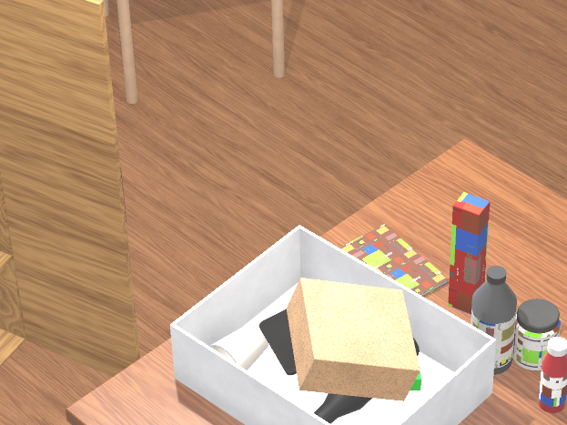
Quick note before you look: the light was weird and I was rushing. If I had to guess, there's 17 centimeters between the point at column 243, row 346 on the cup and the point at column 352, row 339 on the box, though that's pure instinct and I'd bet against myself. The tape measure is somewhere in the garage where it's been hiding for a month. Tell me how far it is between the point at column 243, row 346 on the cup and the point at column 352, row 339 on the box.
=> 22 centimeters.
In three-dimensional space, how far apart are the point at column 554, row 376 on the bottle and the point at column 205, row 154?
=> 193 centimeters.
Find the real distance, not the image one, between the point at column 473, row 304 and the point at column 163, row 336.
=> 141 centimeters.
